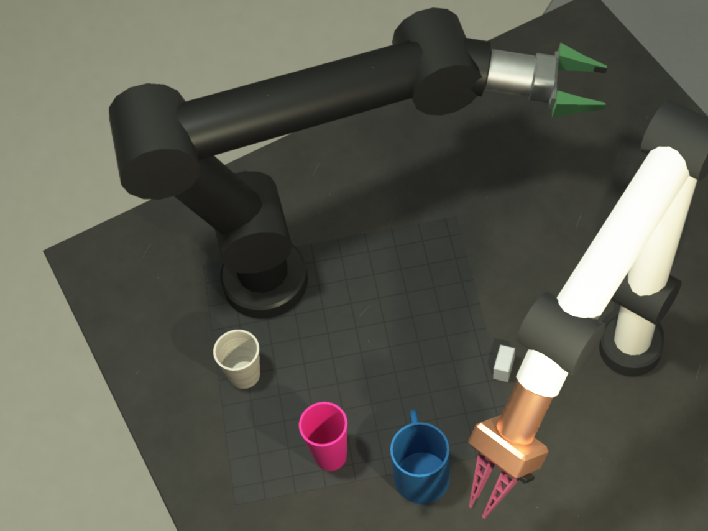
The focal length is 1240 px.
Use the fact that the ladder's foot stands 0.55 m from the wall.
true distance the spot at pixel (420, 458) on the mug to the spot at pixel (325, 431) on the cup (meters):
0.14
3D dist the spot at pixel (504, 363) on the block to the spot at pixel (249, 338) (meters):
0.38
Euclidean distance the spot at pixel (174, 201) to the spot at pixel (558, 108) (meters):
0.68
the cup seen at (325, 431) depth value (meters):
1.78
